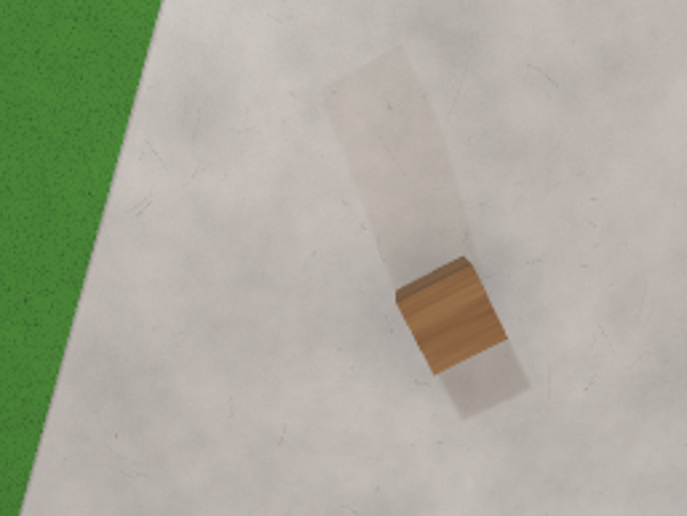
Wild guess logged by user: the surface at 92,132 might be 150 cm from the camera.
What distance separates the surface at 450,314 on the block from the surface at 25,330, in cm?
118.5
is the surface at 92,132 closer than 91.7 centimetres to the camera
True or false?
False.
